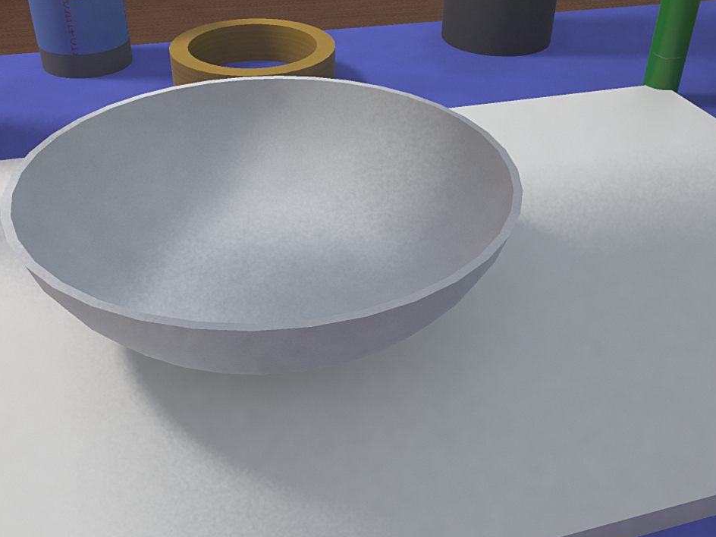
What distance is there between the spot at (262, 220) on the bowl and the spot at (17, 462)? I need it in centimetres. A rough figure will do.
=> 14 centimetres
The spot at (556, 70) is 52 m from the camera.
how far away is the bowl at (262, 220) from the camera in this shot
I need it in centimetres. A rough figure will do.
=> 33 centimetres
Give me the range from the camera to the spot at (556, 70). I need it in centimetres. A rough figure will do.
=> I think there's been a mix-up: it looks like 52 centimetres, not 52 m.
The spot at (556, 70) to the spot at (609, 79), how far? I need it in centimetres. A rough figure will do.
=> 3 centimetres
